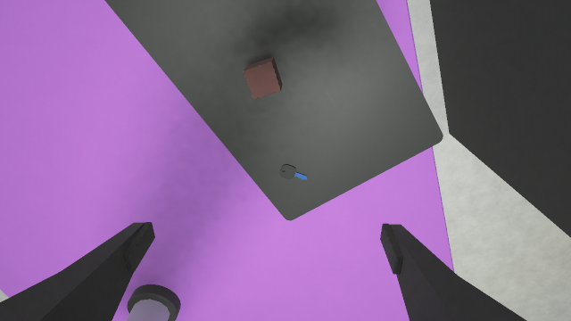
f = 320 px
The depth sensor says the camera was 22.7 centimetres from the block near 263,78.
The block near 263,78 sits 22.7 centimetres from the camera.
